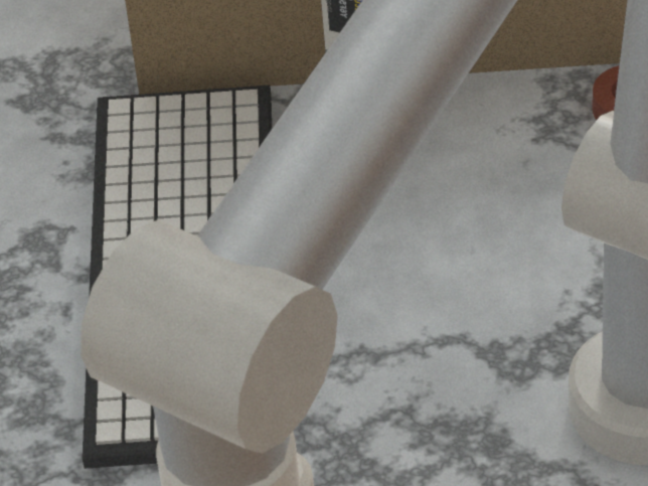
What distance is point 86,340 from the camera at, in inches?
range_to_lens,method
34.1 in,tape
34.1 in
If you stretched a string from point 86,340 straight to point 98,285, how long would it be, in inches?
Around 0.8 in
